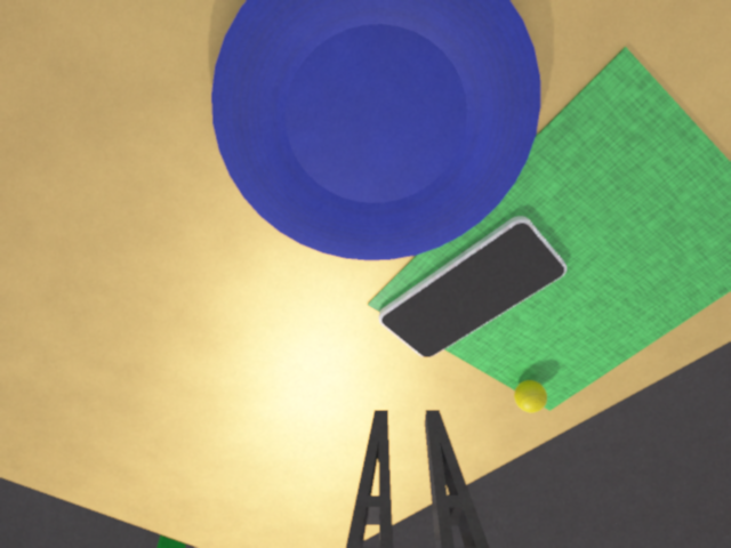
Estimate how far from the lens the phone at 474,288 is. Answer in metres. 0.431 meters.
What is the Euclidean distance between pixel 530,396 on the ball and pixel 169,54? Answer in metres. 0.419 meters.
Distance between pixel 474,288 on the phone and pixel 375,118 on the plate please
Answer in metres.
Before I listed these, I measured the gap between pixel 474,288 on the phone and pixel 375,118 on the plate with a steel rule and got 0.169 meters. 0.169 meters.
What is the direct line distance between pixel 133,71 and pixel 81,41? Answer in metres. 0.032 meters.
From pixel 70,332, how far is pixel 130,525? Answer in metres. 2.163 meters.
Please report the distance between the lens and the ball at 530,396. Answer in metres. 0.491 meters.
